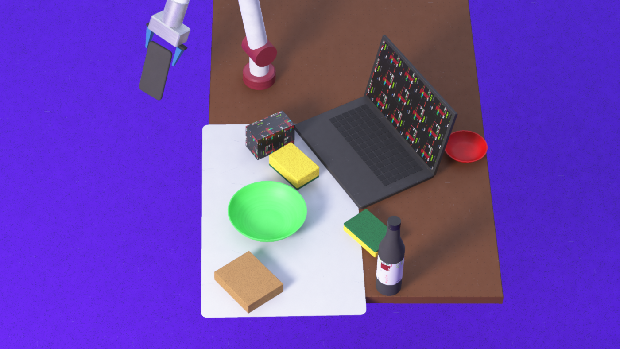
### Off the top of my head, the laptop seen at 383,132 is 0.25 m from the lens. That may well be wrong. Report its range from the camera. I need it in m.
~4.19 m.

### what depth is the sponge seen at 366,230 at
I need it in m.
~3.95 m.

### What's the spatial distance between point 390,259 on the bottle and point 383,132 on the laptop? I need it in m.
~0.53 m.

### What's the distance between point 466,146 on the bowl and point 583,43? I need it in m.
~1.63 m.

